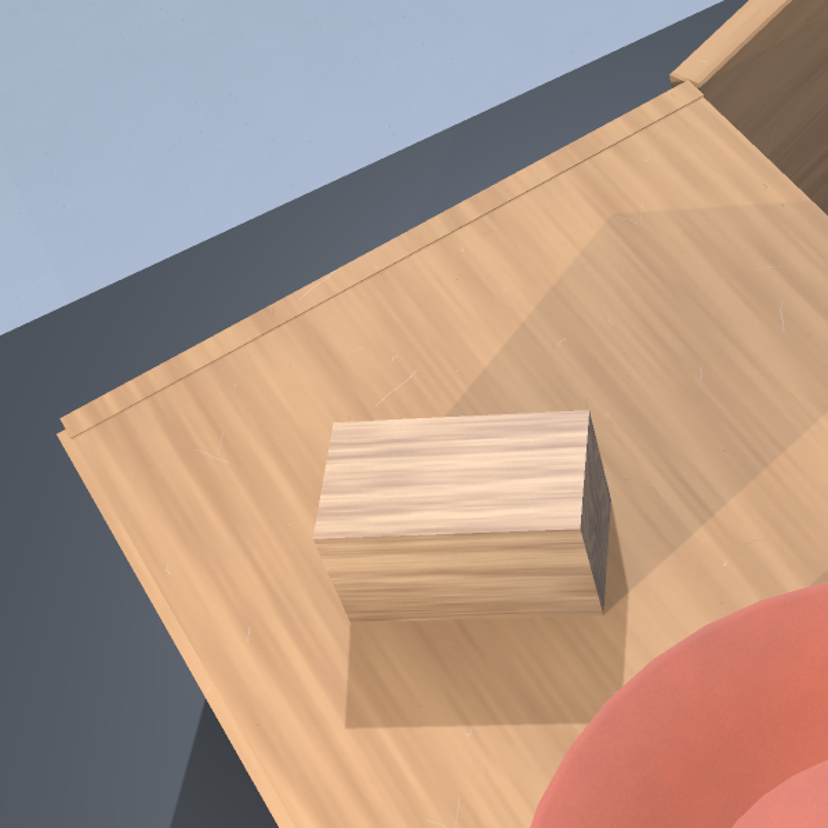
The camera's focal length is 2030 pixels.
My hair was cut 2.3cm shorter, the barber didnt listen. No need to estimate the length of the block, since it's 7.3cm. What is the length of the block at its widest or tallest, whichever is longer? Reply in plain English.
I'll go with the given 7.3cm.
